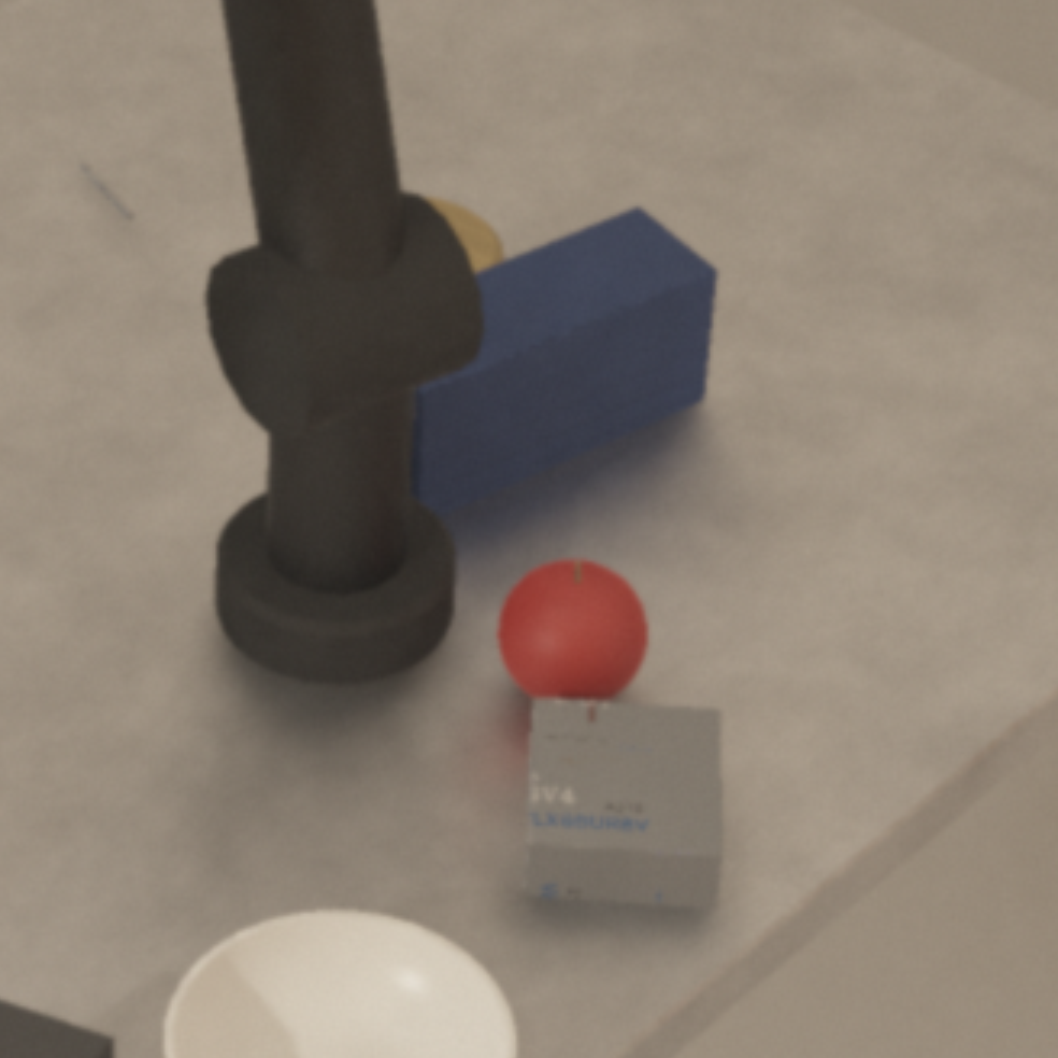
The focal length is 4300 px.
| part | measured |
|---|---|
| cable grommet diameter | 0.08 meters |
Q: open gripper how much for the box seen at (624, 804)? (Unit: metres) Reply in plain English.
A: About 0.08 meters across.
